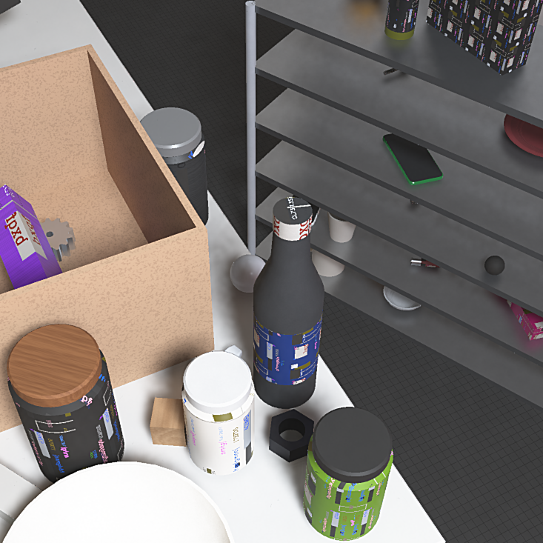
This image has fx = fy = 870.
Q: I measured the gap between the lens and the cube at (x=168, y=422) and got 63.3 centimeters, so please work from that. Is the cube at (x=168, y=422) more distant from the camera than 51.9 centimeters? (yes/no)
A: Yes.
